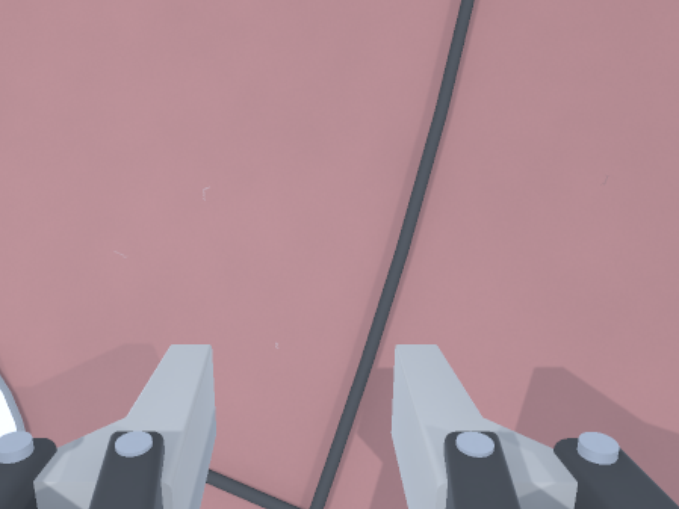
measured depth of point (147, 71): 0.18 metres
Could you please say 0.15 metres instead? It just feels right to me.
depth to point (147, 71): 0.18 metres
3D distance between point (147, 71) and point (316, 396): 0.1 metres
